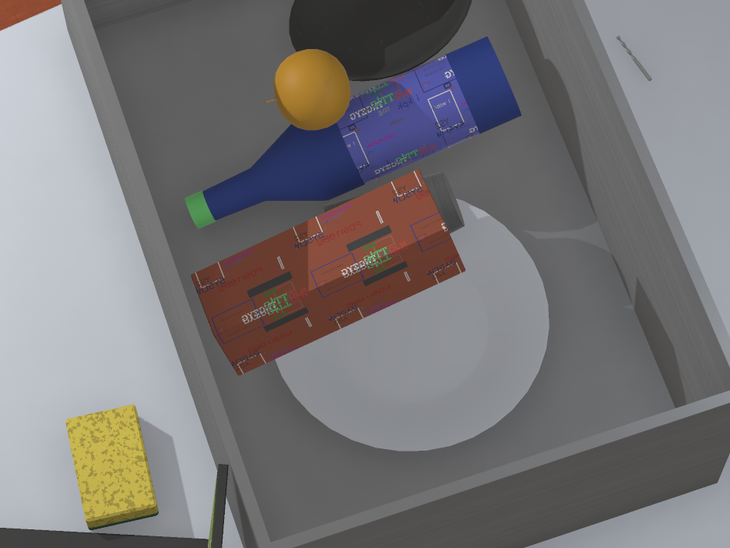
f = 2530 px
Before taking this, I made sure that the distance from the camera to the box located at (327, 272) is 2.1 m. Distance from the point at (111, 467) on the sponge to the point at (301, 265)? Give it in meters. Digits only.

0.24

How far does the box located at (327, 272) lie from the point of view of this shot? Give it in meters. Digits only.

2.1

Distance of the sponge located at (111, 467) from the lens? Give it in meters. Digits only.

2.16

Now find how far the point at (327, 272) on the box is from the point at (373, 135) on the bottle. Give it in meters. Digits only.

0.17

